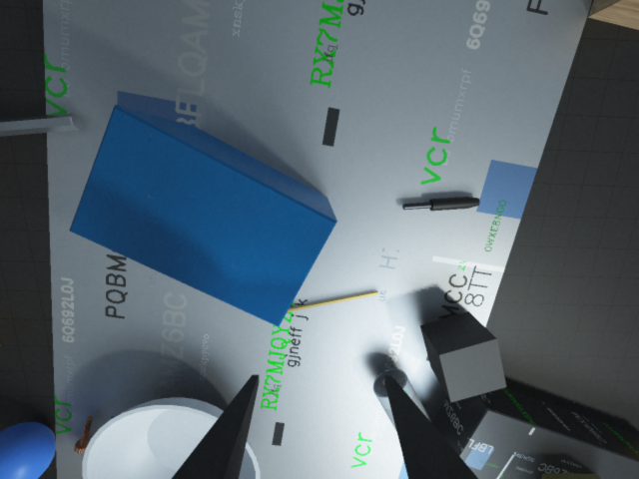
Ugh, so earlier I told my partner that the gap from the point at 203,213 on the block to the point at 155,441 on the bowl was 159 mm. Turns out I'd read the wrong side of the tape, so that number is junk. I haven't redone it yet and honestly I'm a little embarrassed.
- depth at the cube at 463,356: 198 mm
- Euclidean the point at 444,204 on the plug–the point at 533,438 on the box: 166 mm
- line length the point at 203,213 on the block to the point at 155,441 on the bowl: 219 mm
